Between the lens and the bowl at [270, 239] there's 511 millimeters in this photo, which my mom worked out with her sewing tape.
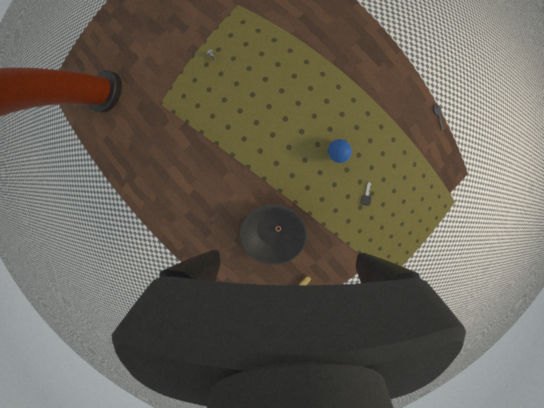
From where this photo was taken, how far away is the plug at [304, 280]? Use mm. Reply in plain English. 533 millimeters.
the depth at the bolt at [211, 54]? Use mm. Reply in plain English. It's 379 millimeters away.
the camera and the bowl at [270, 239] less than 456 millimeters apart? no
